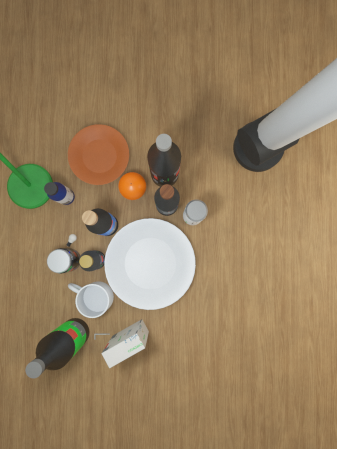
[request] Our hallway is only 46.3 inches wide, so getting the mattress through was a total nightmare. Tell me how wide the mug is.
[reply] 3.7 inches
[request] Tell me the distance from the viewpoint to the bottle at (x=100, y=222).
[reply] 31.7 inches
